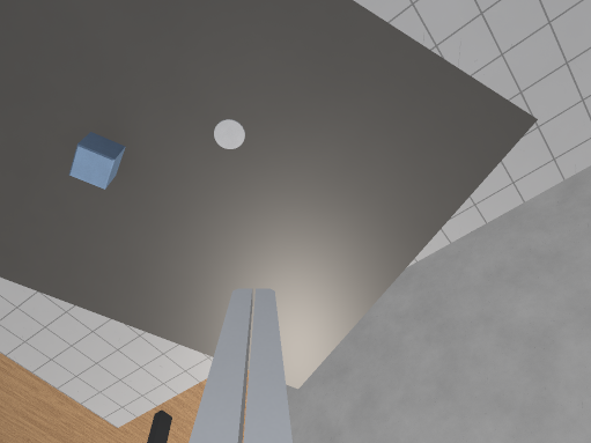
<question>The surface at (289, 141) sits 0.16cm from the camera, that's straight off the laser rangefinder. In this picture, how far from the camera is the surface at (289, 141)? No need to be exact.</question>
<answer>It looks closer to 35cm, so I'd double-check that 0.16cm.</answer>
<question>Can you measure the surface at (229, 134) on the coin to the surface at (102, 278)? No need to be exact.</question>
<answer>Approximately 20cm.</answer>
